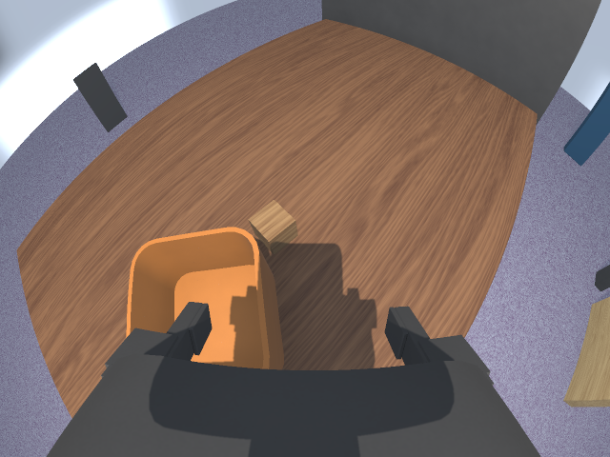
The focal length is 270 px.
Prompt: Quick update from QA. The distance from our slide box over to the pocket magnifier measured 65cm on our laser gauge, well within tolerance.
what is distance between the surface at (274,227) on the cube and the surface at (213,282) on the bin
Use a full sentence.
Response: Measured point to point, the surface at (274,227) on the cube and the surface at (213,282) on the bin are 7.9cm apart.

